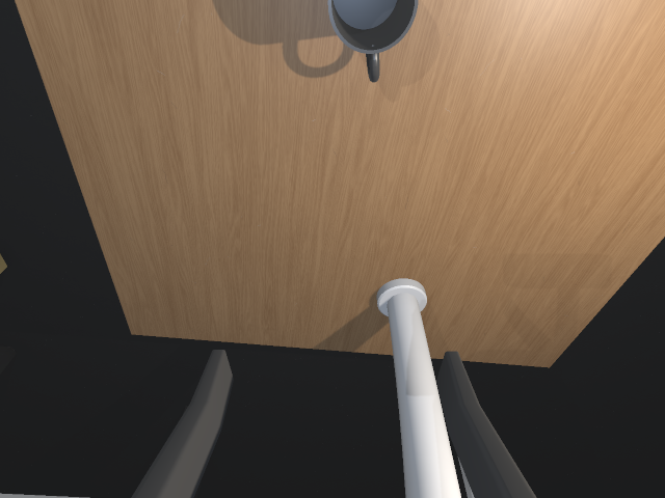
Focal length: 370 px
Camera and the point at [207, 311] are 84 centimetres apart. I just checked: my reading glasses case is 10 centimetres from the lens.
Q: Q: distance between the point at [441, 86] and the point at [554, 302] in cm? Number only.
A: 55.7
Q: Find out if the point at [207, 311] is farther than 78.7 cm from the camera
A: Yes
